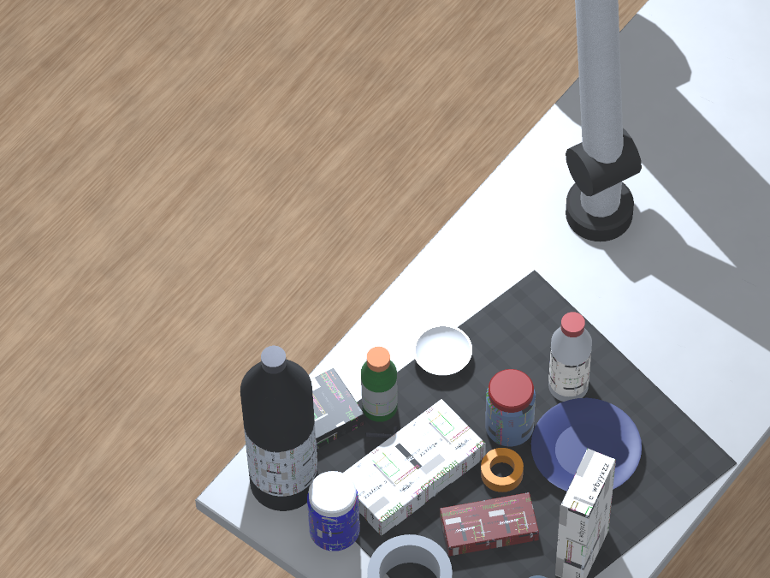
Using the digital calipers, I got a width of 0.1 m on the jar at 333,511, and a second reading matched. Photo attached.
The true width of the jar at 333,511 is 0.1 m.
